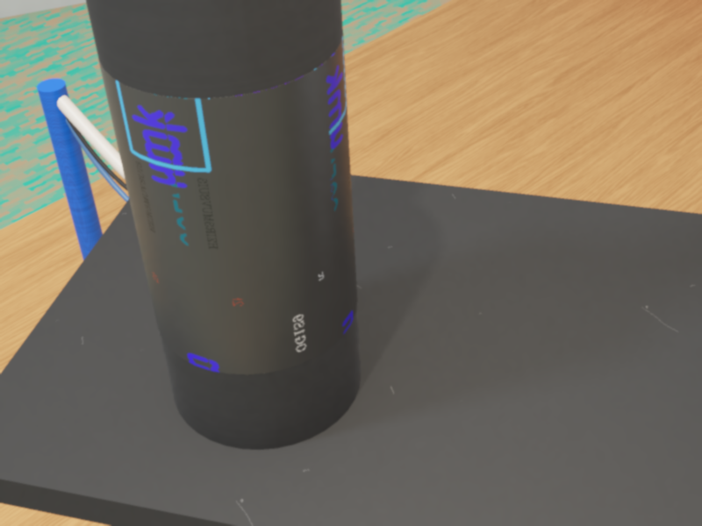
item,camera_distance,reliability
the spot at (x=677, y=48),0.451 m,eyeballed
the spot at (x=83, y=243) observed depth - 0.848 m
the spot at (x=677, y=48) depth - 1.314 m
